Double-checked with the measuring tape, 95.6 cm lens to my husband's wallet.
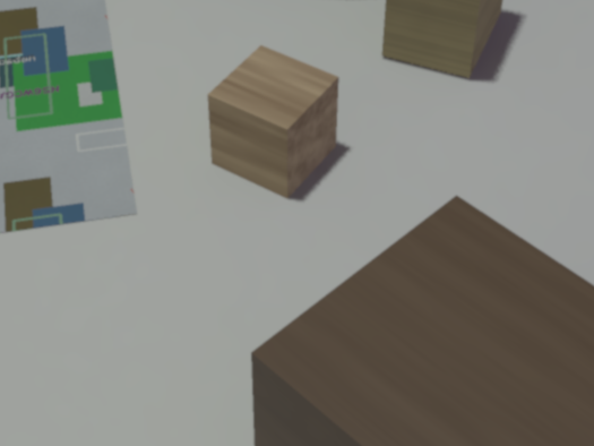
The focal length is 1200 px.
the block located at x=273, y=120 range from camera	30.9 cm
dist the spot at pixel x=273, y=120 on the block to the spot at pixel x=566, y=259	8.4 cm
